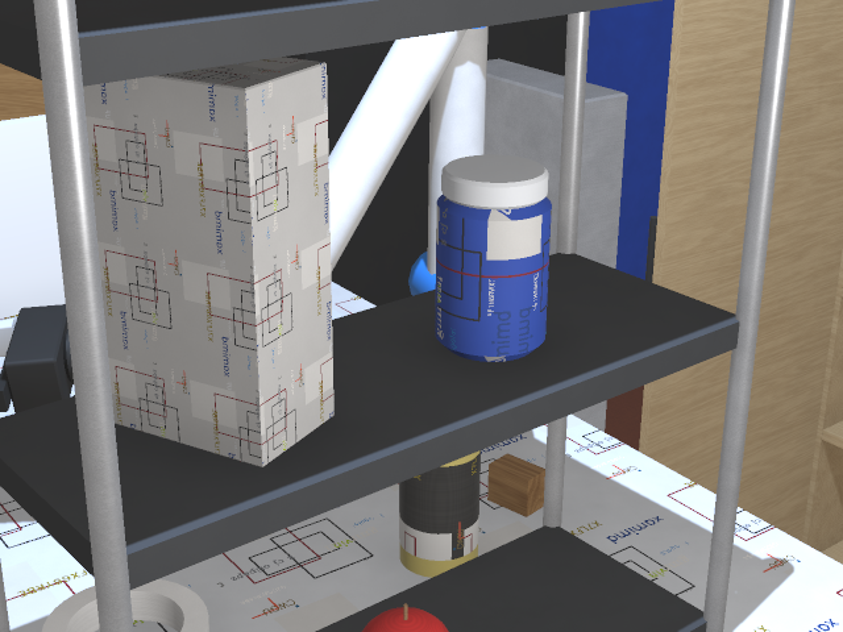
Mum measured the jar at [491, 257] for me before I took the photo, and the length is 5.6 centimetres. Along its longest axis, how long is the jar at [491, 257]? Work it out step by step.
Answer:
Real size ≈ 5.6 cm, as given
No estimate is needed, so the answer is 5.6 cm.
